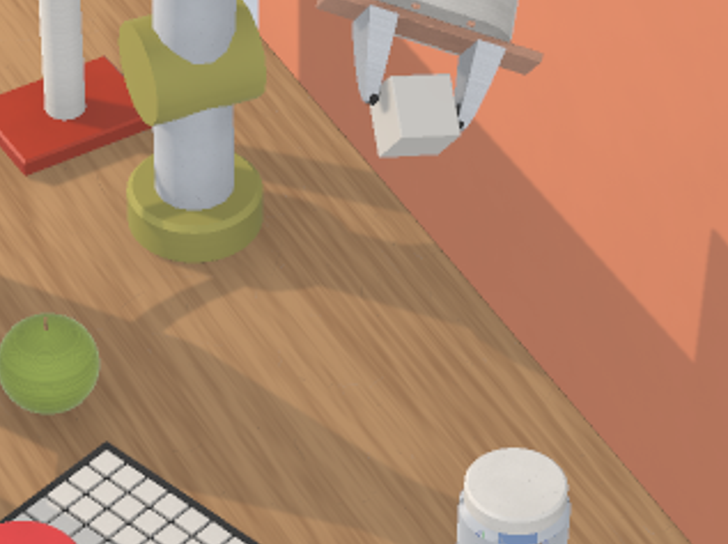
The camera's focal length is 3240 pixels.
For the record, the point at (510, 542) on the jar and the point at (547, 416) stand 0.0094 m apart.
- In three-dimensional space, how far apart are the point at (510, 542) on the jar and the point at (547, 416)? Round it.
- That 0.0094 m doesn't fit this picture. I'd estimate 0.2 m.
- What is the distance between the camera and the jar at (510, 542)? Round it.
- about 1.9 m
